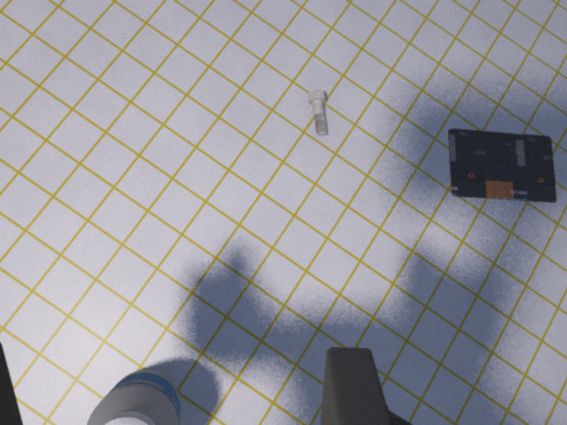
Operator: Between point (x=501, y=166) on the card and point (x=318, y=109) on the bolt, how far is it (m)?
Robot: 0.15 m
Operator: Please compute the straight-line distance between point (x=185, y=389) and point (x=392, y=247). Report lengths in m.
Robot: 0.173 m
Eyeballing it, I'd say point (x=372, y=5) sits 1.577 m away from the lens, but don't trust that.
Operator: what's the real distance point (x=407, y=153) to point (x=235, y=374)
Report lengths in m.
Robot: 0.204 m
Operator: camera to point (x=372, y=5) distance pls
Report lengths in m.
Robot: 0.4 m
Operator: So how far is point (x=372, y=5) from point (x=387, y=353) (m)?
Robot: 0.268 m
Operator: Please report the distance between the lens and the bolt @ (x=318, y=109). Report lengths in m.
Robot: 0.363 m
